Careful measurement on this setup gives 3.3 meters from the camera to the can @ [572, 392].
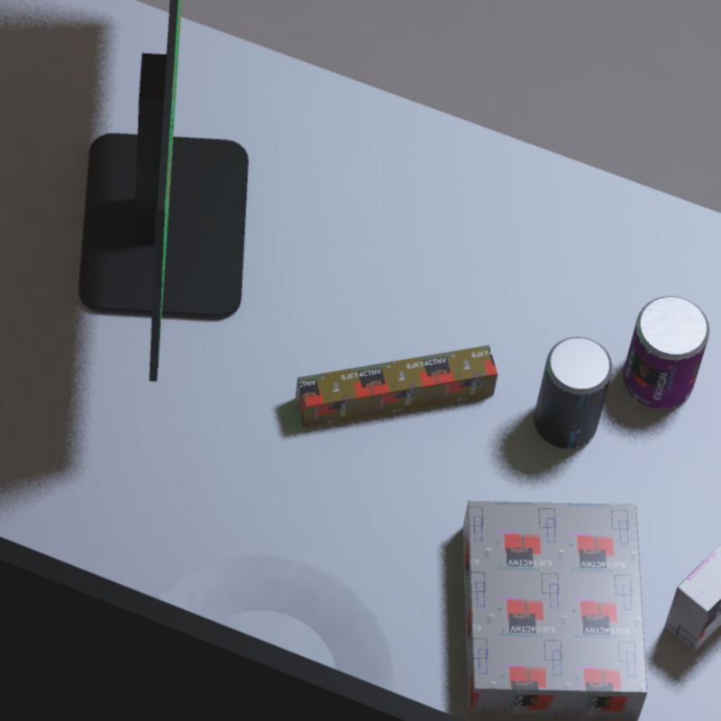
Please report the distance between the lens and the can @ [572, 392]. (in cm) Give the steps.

Depth = 330.0 cm (your figure)
No estimate is needed, so the answer is 330.0 cm.
